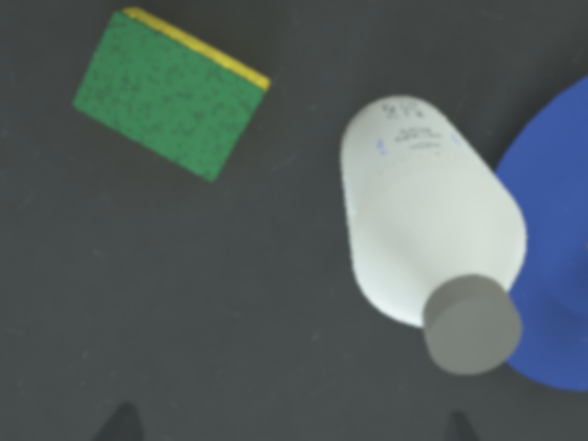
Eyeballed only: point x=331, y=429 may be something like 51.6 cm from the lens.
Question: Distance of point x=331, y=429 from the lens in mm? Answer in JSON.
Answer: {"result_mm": 422}

